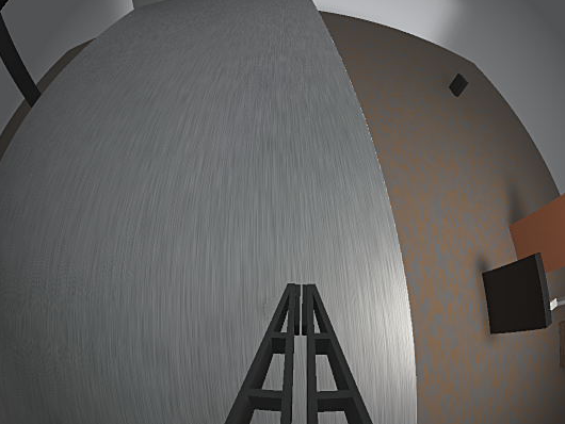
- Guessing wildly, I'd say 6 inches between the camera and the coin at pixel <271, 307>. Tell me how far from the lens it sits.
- Depth: 9 inches.
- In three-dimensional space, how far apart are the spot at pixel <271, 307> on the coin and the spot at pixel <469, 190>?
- The distance is about 77 inches.
